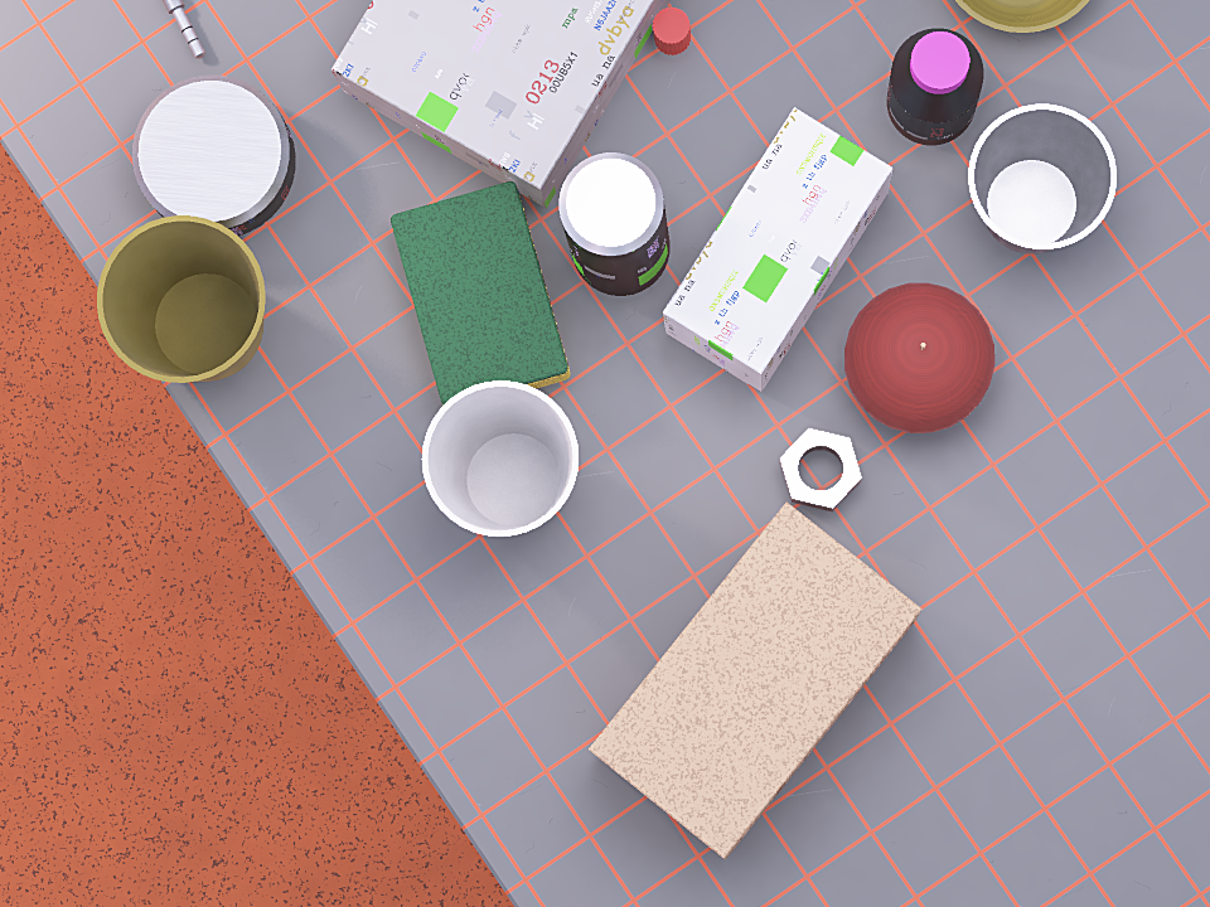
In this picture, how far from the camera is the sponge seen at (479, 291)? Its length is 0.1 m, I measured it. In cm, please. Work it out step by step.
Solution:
True size = 10.0 cm (given)
Endpoints: (452, 198), (503, 380)
Apparent size = √((503 − 452)² + (380 − 198)²) = 189 px
Focal length ≈ 3600 px
Depth = focal length × true size / apparent size = 3600 × 10.0 / 189 = 190.5 cm
